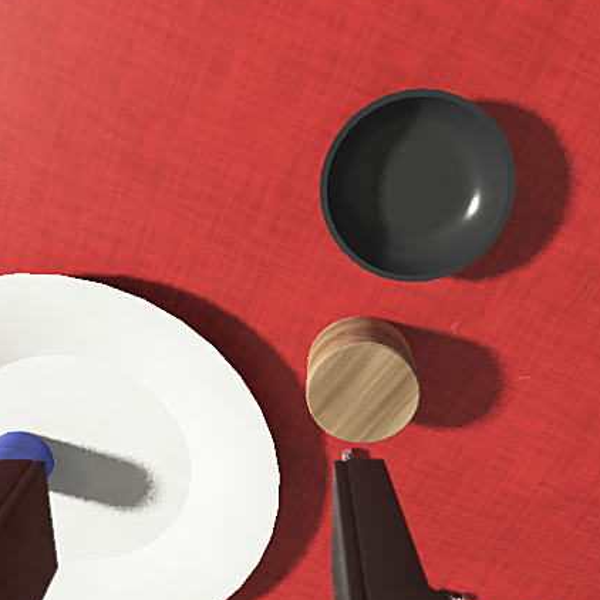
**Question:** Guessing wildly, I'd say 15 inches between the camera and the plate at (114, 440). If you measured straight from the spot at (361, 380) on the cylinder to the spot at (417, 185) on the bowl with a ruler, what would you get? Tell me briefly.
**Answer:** Somewhere around 3.5 inches.

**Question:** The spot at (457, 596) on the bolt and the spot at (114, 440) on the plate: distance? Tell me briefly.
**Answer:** approx 8.2 inches

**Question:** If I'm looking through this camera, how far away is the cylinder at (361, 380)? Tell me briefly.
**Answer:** It's 11.5 inches away.

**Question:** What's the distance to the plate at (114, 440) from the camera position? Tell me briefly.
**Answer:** Somewhere near 13.4 inches.

